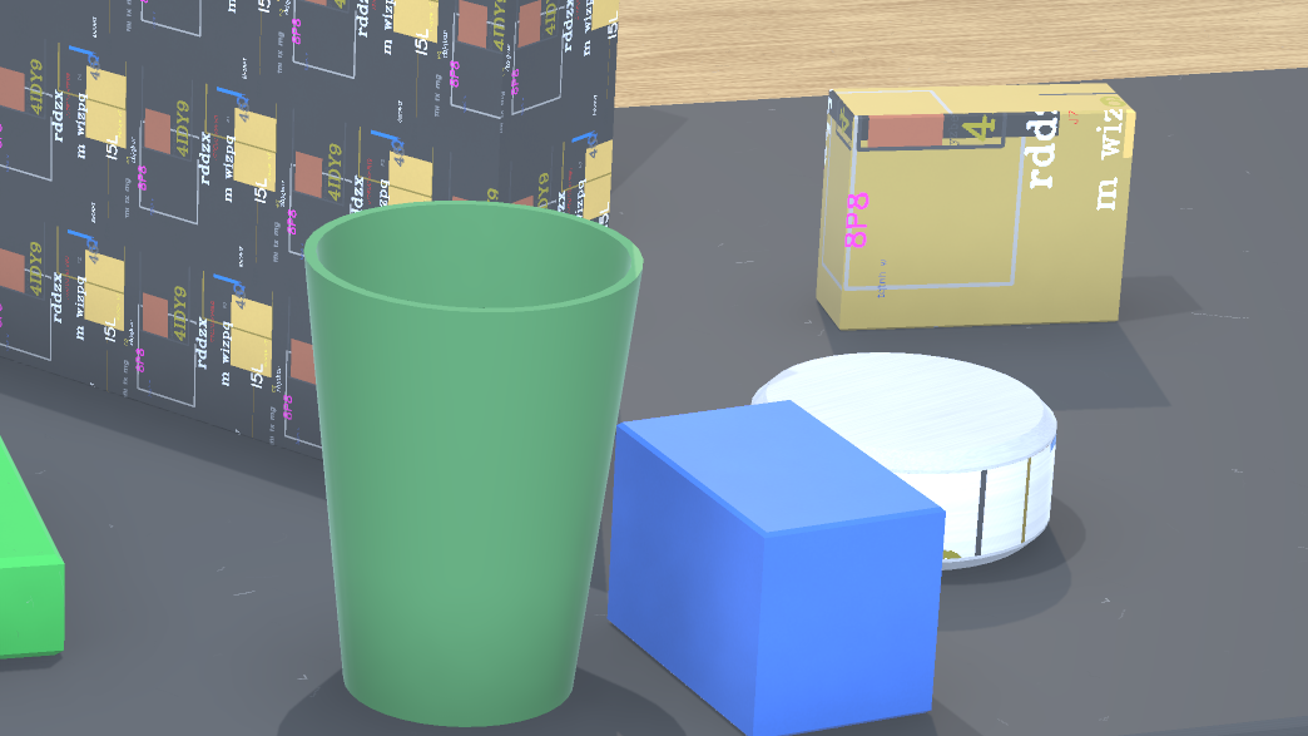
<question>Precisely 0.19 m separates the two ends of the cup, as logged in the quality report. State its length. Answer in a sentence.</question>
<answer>Along its longest axis, the cup measures 0.19 m.</answer>
